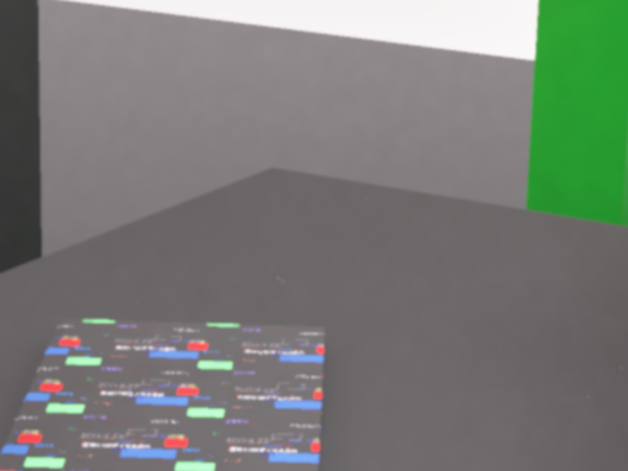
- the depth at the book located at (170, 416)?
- 40.8 inches
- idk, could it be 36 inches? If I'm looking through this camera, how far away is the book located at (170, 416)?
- 40.8 inches
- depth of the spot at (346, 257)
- 54.1 inches
